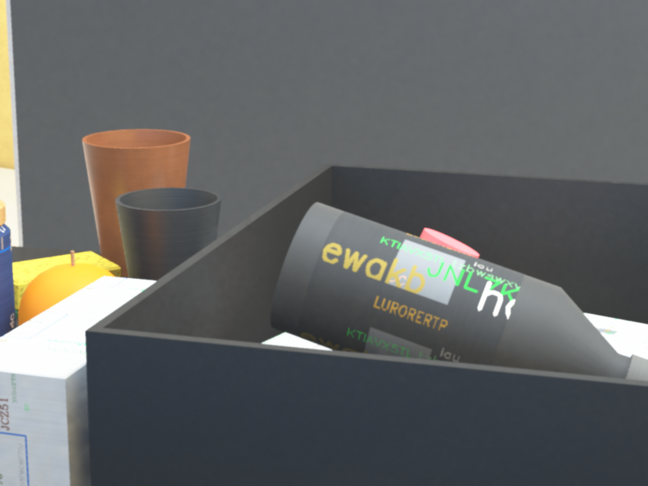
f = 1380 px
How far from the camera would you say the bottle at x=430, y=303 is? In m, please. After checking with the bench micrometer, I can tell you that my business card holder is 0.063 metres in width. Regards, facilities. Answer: roughly 0.656m
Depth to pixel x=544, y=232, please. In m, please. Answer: roughly 0.957m
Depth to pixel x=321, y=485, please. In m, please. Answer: roughly 0.609m
